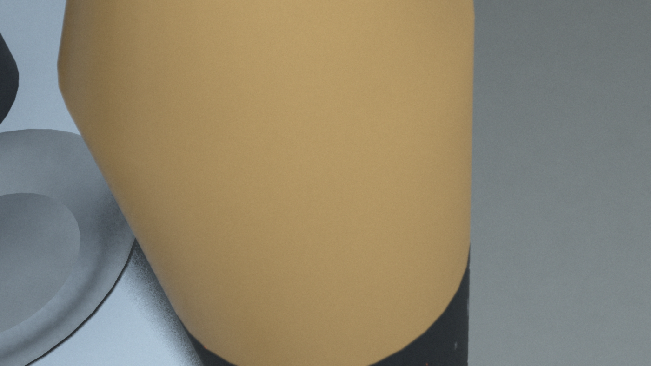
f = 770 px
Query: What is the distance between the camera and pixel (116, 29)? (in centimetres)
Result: Approx. 13.1cm.
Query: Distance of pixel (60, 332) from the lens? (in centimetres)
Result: Approx. 37.3cm.
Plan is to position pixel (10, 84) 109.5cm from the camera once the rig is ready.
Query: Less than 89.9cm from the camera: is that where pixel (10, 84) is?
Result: Yes.
